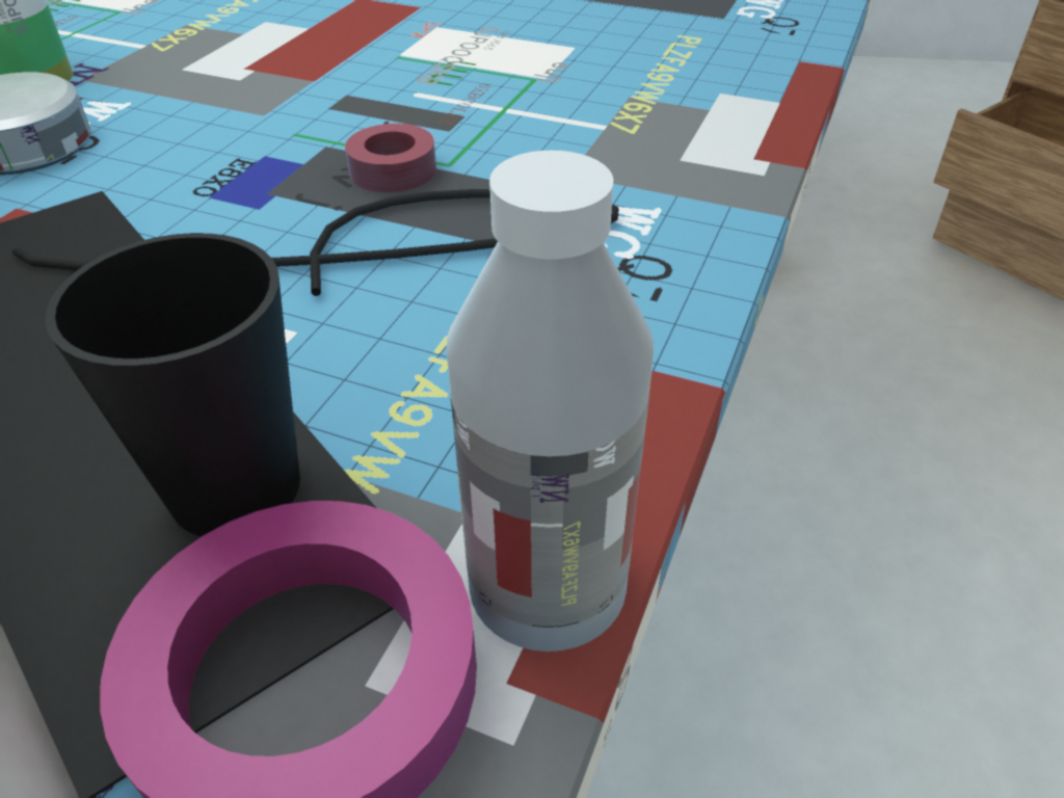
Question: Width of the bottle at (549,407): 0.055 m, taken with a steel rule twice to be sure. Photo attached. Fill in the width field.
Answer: 0.055 m.

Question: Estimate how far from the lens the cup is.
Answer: 0.279 m.

